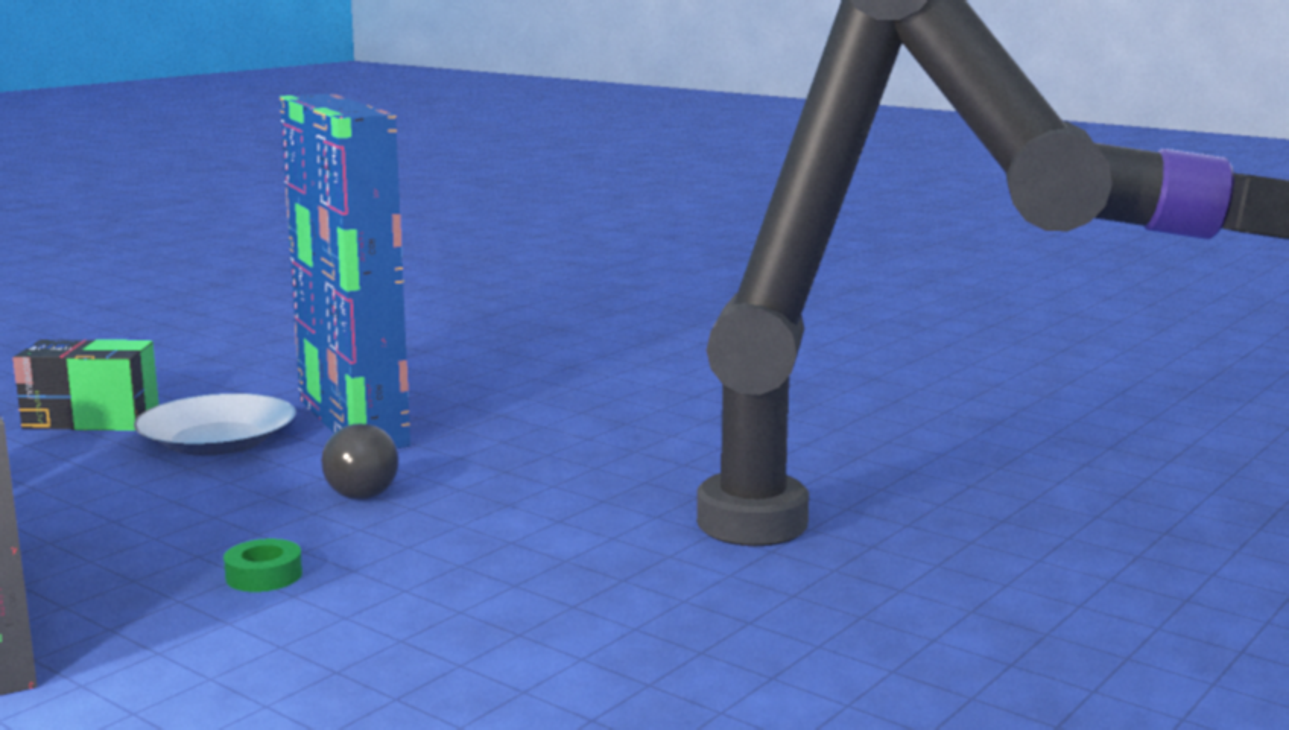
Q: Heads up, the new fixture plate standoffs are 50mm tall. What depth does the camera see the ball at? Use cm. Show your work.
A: Physical size ≈ 6.4 cm
Endpoints: (321, 461), (397, 461)
Size in the image = 397 − 321 = 76 px
Focal length ≈ 1500 px
Depth = focal length × physical size / size in the image = 1500 × 6.4 / 76 = 126.3 cm
